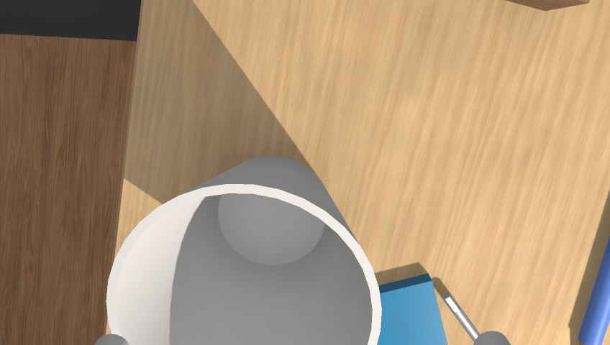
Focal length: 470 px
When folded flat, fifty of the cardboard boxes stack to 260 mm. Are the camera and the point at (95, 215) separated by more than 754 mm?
yes
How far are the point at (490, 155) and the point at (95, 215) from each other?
986 mm
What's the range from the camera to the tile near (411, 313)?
254 mm
